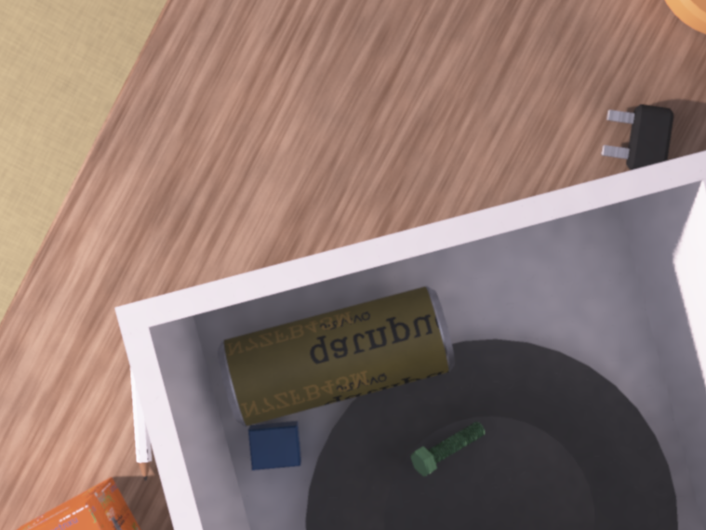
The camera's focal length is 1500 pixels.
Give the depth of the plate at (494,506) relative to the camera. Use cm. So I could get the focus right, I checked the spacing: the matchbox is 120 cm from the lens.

About 92.9 cm

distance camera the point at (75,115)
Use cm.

About 187 cm

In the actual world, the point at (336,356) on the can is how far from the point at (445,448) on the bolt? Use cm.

About 9.8 cm

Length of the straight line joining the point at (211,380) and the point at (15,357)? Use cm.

About 12.4 cm

